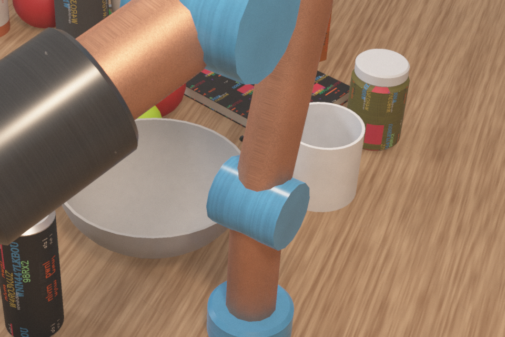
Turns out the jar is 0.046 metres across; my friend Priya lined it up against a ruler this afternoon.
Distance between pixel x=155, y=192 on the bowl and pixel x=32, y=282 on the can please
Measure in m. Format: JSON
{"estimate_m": 0.176}
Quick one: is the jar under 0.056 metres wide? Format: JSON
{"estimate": true}
